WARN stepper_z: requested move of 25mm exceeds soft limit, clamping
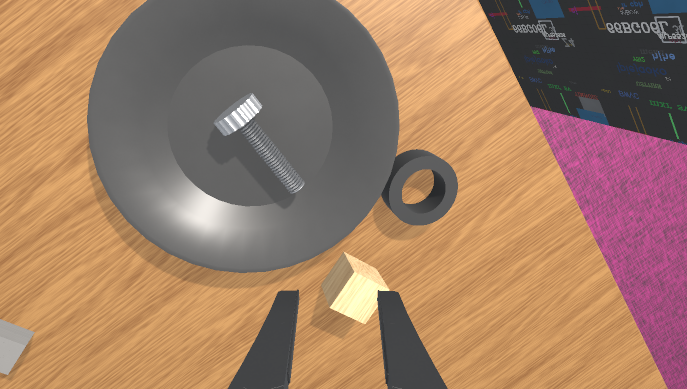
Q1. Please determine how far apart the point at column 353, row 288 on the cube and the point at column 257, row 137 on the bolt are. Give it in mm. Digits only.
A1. 121

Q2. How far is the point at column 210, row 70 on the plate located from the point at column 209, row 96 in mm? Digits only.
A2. 15

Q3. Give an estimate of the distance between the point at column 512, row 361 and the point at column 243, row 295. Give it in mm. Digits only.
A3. 250

